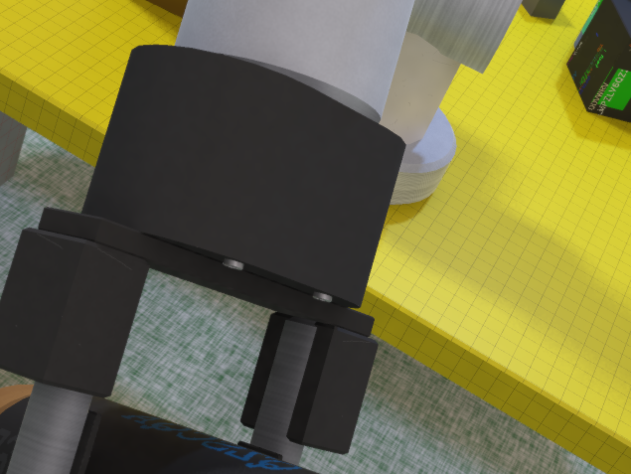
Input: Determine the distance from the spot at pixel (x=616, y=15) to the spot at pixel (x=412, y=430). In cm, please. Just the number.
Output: 91.3
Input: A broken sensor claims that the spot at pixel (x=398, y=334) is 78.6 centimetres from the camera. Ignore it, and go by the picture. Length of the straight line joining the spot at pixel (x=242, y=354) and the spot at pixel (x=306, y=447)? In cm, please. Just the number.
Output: 16.9
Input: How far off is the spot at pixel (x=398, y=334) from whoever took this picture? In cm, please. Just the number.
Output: 80.2
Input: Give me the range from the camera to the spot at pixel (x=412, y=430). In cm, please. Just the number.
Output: 183.6
